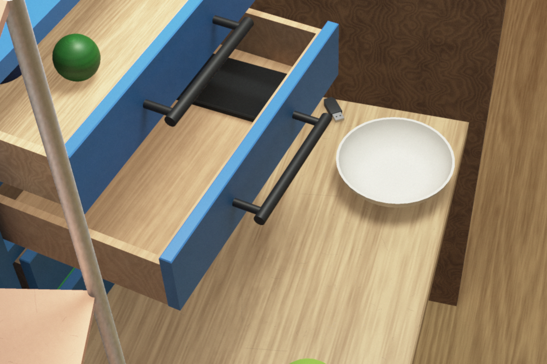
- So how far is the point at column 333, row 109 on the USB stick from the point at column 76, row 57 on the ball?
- roughly 47 centimeters
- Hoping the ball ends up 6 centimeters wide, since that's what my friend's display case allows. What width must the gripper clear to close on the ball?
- roughly 4.2 centimeters
